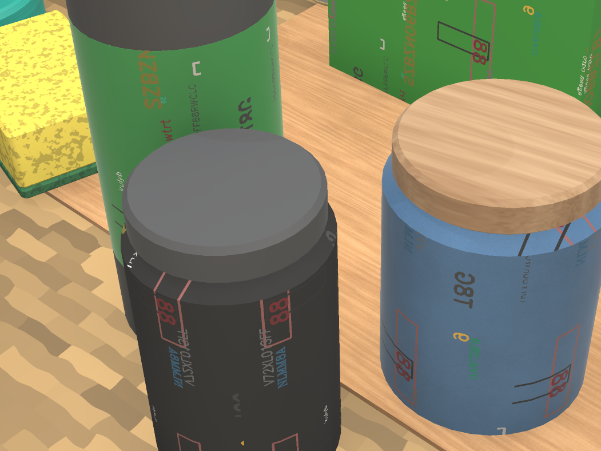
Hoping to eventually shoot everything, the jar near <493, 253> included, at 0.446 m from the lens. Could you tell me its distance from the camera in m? 0.37
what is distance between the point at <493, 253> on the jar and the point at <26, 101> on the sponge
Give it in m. 0.287
